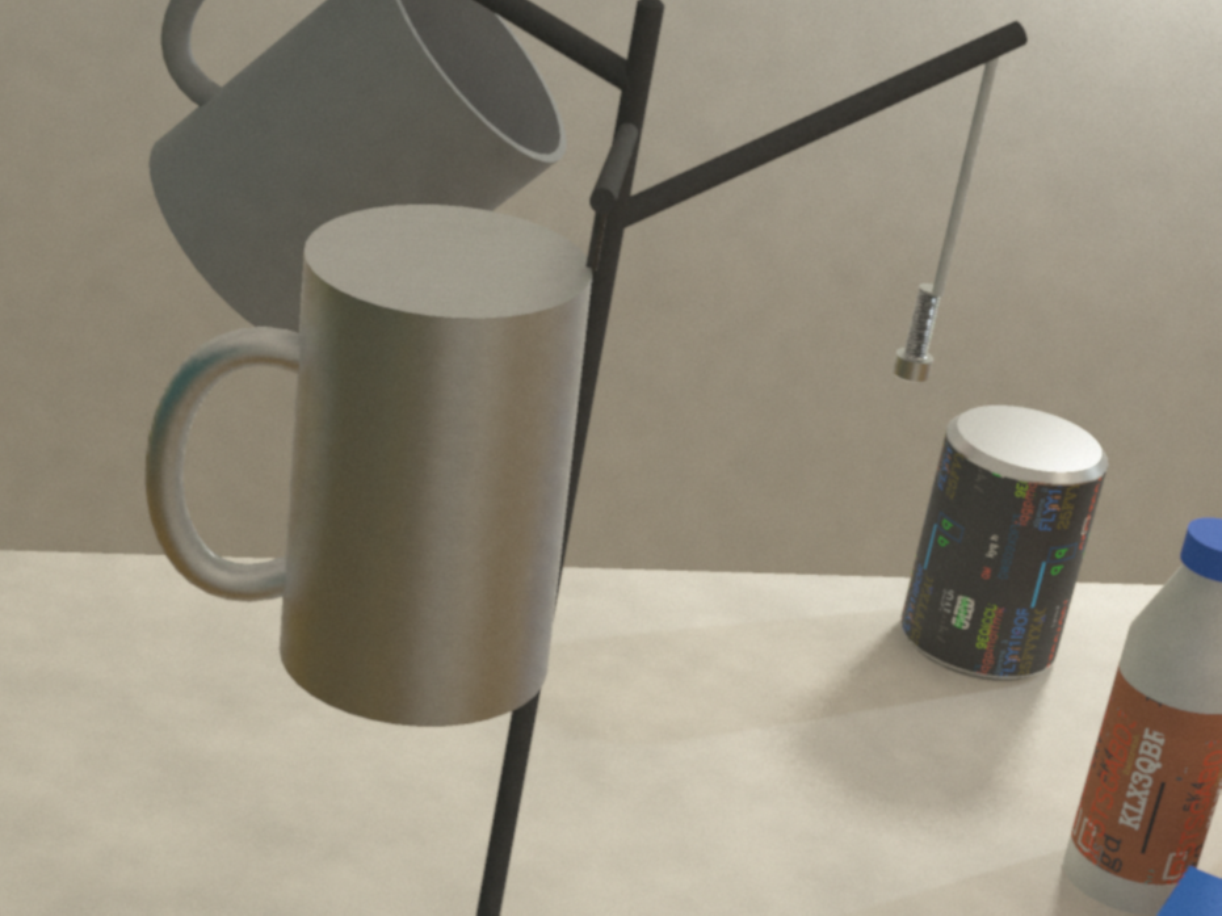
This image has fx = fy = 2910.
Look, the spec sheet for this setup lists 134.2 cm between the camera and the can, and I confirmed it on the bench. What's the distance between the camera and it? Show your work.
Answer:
Depth ≈ 134.2 cm (as stated)
Answer: 134.2 cm
